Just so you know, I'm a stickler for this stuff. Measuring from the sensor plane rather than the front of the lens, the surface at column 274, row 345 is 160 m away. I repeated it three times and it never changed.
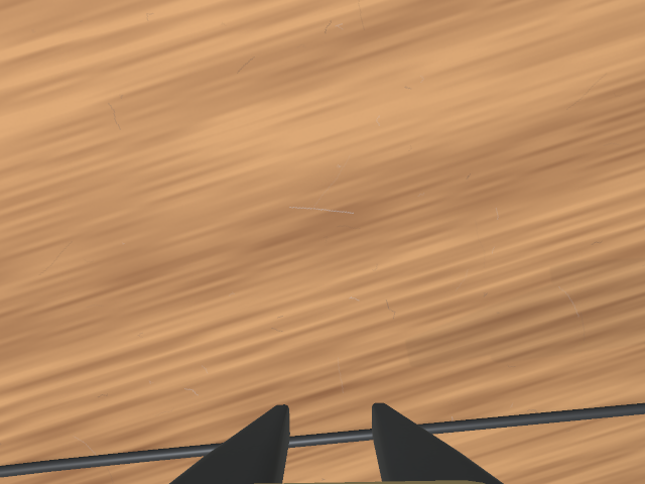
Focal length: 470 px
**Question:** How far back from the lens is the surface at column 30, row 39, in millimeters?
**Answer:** 133 mm

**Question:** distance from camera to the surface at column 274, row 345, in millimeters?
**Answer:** About 157 mm, going by the photo. Is 160 m a typo?

